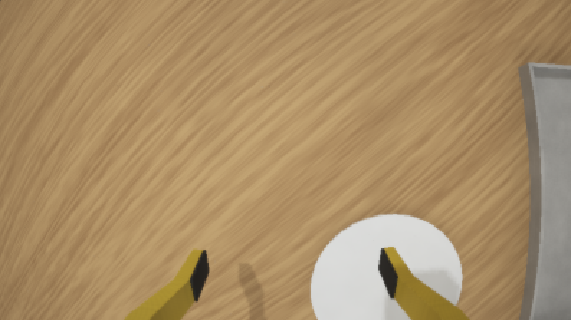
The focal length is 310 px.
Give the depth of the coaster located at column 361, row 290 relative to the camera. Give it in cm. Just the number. 18.5
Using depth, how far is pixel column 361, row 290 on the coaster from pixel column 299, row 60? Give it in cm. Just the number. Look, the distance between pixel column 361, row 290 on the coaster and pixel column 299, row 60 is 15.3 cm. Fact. 15.3
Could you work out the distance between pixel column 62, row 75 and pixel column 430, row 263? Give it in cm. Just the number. 34.5
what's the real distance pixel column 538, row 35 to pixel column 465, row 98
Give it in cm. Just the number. 8.9
